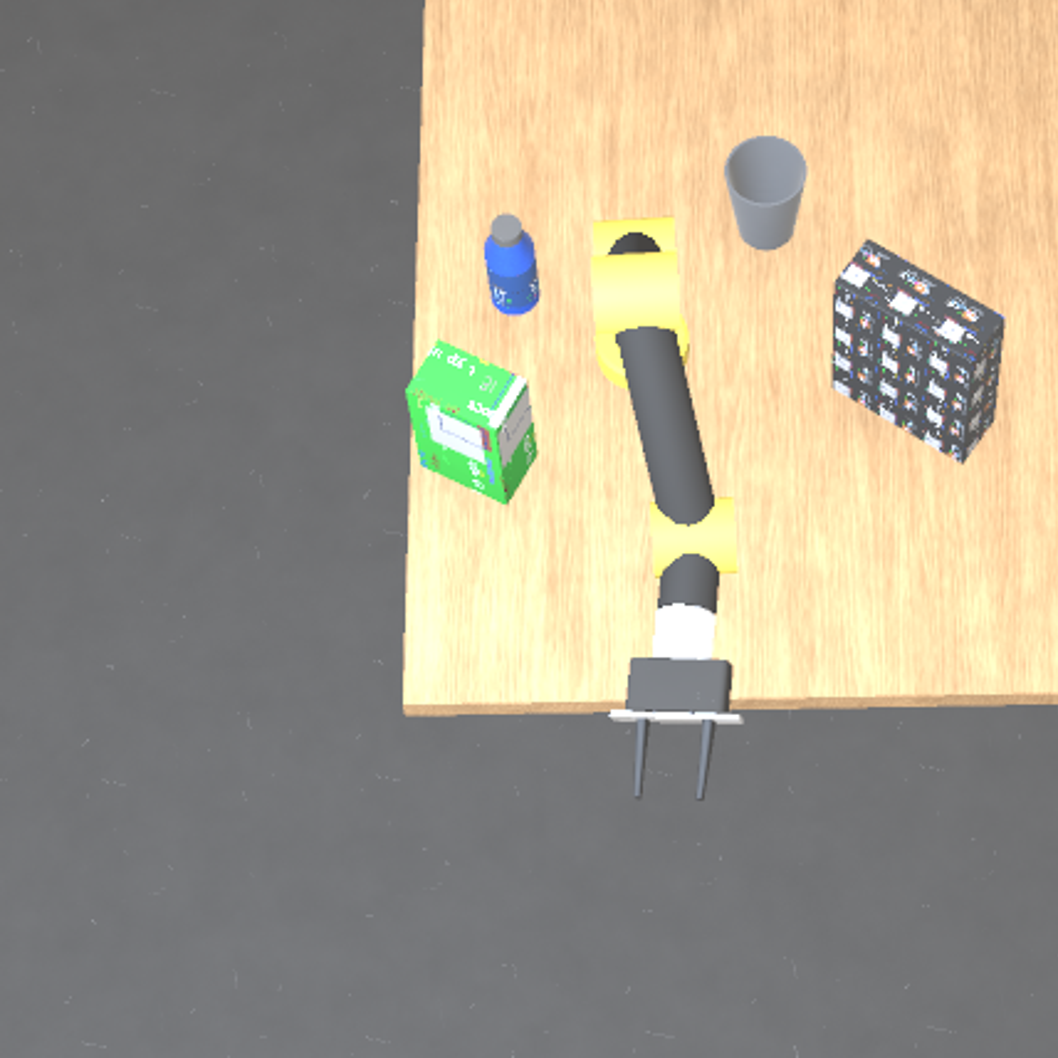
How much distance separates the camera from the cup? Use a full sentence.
Seen from the camera, the cup lies at a depth of 358 centimeters.

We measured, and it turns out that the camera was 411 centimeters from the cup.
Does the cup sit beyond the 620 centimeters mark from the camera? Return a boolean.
False

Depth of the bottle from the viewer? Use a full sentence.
The range from the camera to the bottle is 397 centimeters.

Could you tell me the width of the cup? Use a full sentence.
The width of the cup is 8 centimeters.

